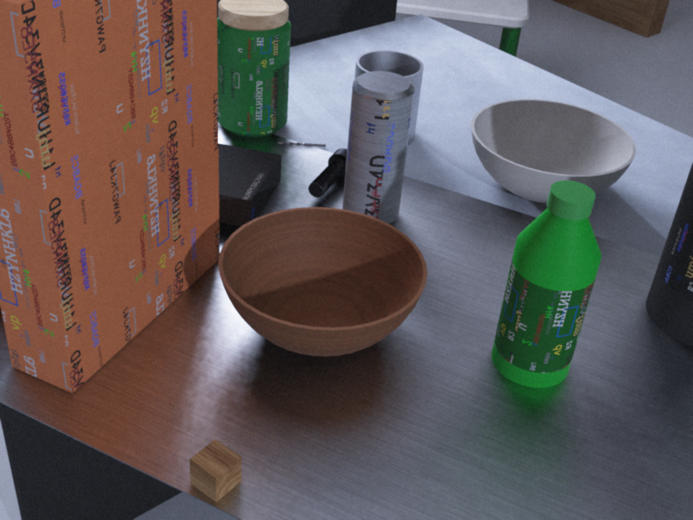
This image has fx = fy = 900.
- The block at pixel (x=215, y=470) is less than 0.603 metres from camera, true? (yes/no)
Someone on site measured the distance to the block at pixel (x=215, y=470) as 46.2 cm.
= yes
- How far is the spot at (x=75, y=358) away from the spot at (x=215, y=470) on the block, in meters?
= 0.115
